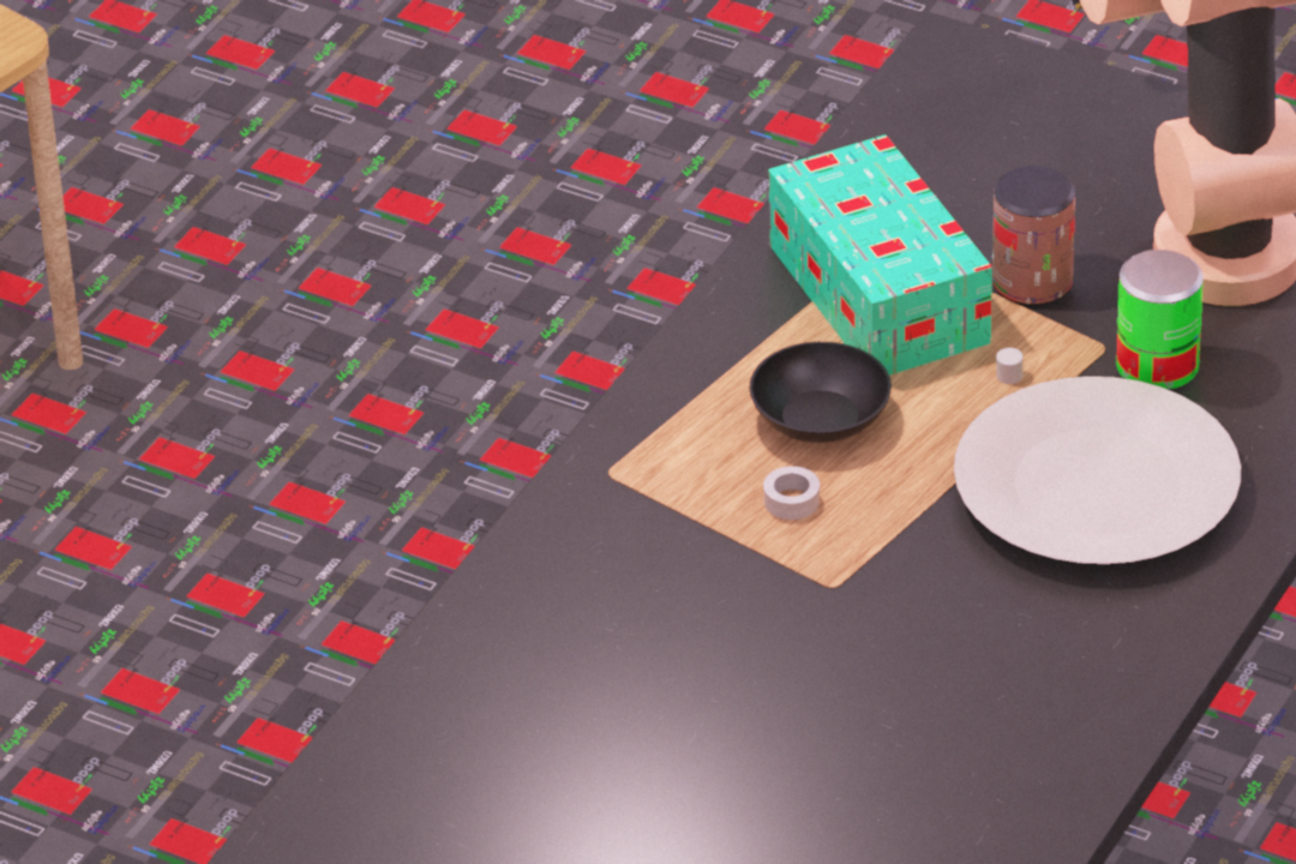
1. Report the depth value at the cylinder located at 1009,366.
roughly 16.1 feet
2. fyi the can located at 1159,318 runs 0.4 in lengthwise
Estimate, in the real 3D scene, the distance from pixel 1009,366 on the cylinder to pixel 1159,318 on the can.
roughly 0.5 feet
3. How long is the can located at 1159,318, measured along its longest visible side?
Roughly 0.4 feet. The 0.4 in figure must have the wrong number or unit.
